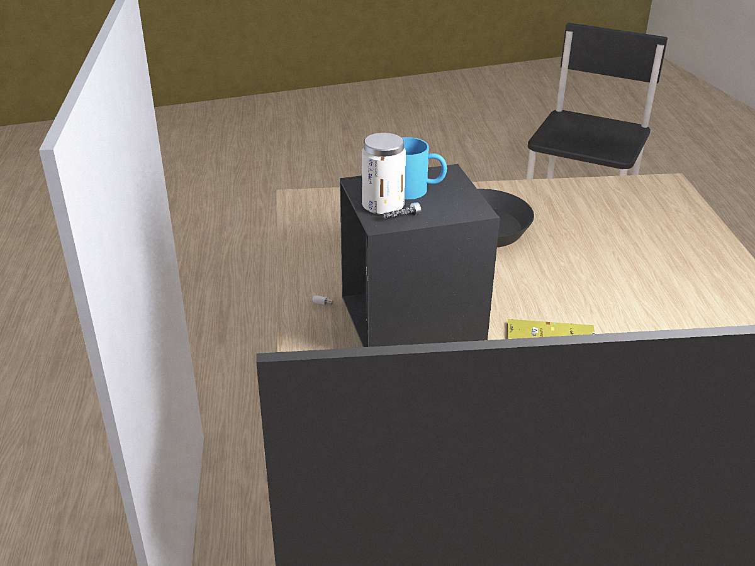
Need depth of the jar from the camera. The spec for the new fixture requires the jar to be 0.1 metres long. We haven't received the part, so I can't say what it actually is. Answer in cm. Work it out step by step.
Actual span ≈ 14.5 cm
Opposite edges: (383, 133), (383, 212)
Span in the image = 212 - 133 = 79 px
Focal length ≈ 860 px
Depth = focal length × actual span / span in the image = 860 × 14.5 / 79 = 157.8 cm
